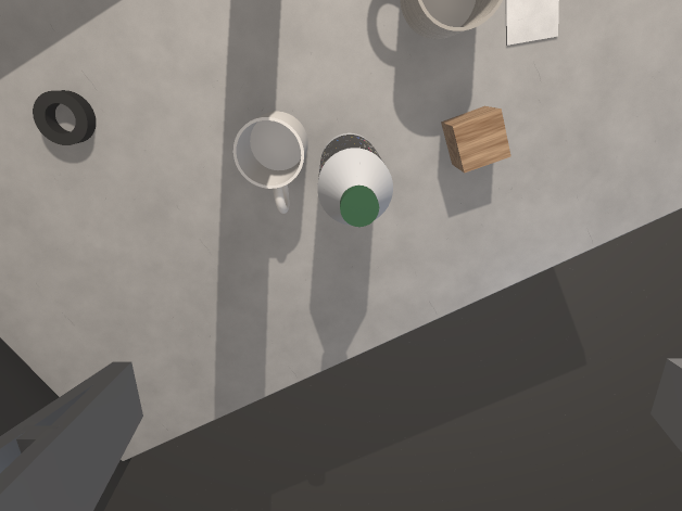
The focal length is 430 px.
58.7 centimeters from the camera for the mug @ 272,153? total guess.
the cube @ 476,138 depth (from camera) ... 45.5 centimeters
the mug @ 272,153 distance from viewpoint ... 50.3 centimeters
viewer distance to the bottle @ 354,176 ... 35.1 centimeters
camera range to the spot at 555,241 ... 55.7 centimeters
